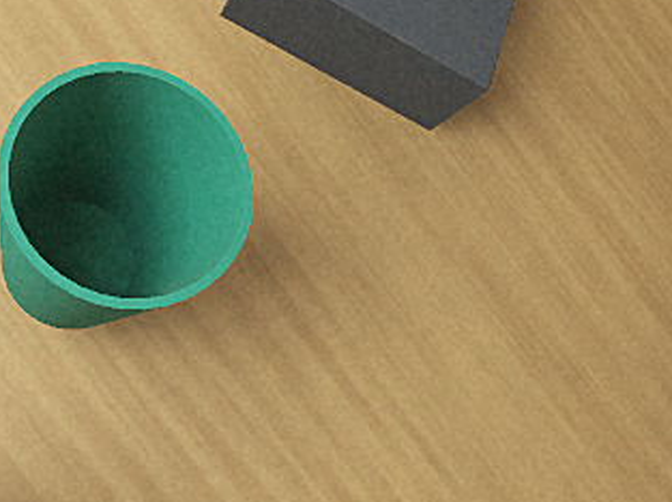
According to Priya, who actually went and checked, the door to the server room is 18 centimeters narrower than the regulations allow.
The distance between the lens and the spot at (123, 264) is 35 centimeters.
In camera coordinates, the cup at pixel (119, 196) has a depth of 33 centimeters.
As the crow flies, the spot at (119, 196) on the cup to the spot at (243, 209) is 8 centimeters.
